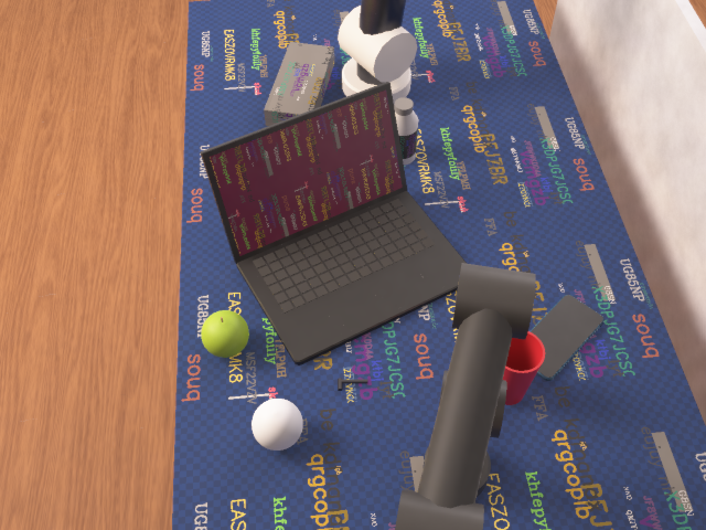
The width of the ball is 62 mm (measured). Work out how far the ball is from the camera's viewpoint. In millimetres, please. approximately 1003 mm
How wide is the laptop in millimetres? approximately 297 mm
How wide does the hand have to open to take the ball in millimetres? 62 mm
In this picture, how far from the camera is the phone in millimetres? approximately 1145 mm
